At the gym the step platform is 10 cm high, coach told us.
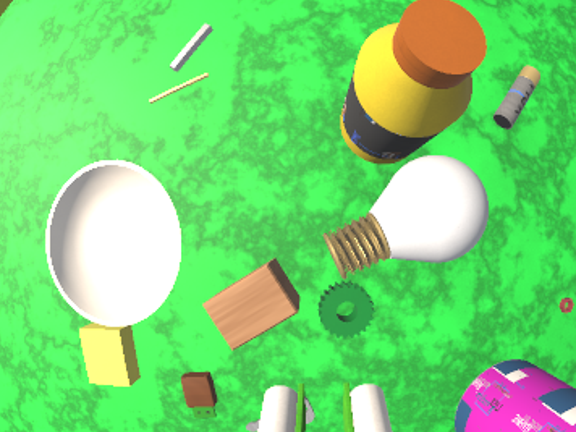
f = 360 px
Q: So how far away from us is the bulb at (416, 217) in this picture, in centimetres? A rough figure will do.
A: 15 cm
